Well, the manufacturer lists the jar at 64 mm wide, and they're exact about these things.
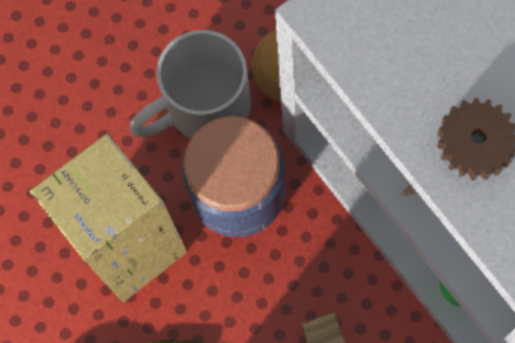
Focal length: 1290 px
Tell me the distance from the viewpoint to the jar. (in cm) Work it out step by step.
Physical span = 6.4 cm (from the question)
Endpoints: (183, 176), (284, 176)
Apparent span = 284 - 183 = 101 px
Distance = focal length * physical span / apparent span = 1290 * 6.4 / 101 = 81.7 cm
